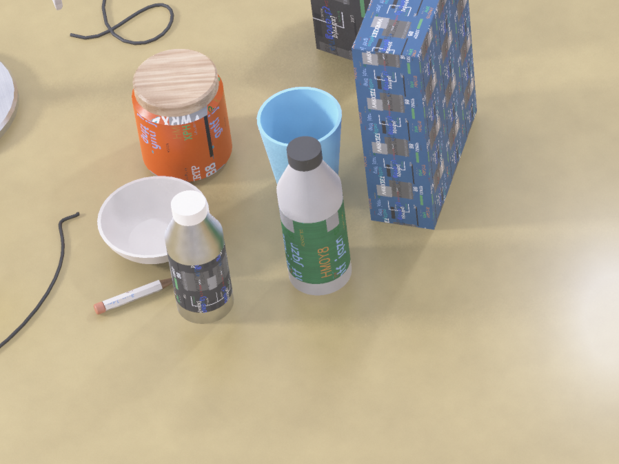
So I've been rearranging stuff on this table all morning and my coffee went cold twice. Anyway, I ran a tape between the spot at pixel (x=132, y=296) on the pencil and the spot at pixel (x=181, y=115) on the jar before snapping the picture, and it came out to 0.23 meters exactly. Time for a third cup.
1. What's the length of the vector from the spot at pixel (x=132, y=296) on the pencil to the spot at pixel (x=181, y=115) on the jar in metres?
0.23 meters.
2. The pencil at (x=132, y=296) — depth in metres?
3.79 meters.
